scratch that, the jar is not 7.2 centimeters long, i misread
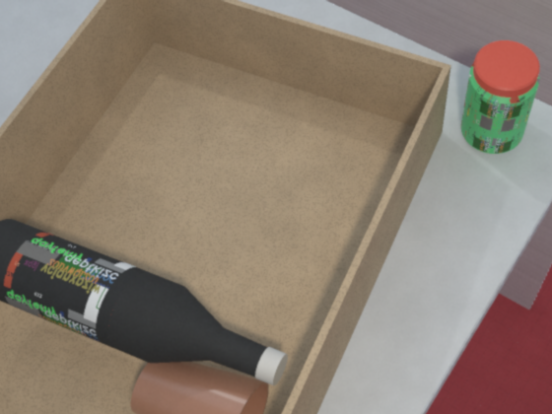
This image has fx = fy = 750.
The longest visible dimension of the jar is 12.9 centimeters.
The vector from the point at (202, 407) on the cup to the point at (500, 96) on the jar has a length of 43.5 centimeters.
